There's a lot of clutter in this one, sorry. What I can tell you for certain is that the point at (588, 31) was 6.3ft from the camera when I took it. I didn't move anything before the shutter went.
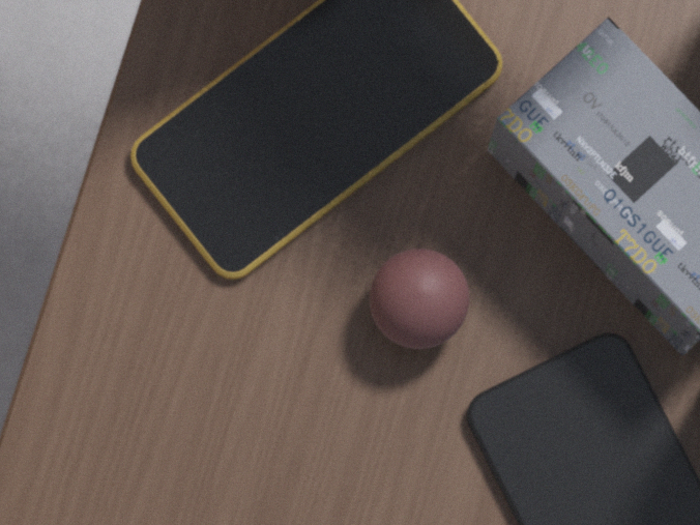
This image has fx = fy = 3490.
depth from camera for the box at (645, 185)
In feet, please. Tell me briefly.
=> The depth is 6ft.
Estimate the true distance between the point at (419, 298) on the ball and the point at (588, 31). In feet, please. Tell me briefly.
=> It comes to 0.6ft.
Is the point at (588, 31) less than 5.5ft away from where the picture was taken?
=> no
